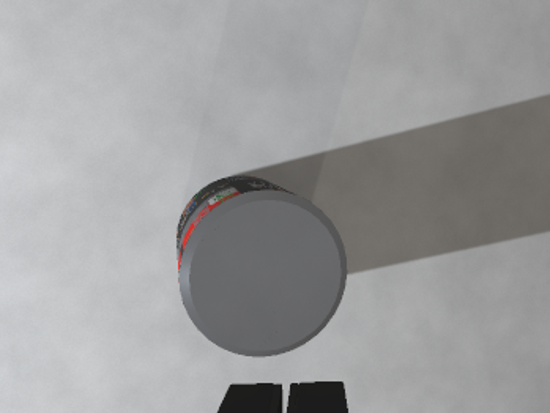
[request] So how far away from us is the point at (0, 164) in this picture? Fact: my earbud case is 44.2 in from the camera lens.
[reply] 14 in
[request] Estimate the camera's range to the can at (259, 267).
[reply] 10.7 in
